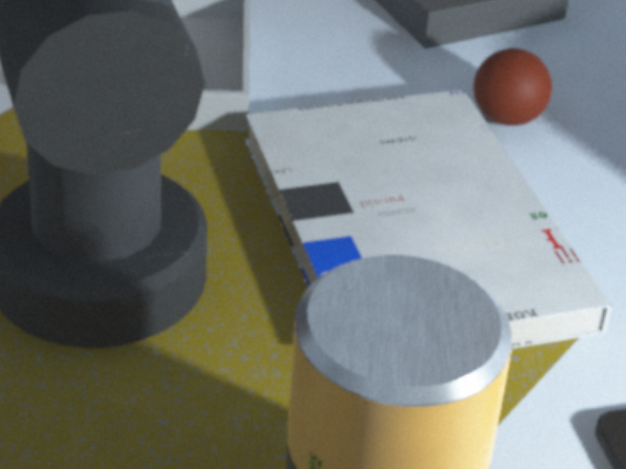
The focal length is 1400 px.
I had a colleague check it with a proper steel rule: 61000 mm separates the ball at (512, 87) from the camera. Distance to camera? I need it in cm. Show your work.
61000 mm can't be right, so I'll go by the picture.
True size ≈ 4.2 cm
Endpoints: (473, 86), (551, 86)
Apparent size = 551 - 473 = 78 px
Depth = focal length * true size / apparent size = 1400 * 4.2 / 78 = 75.4 cm
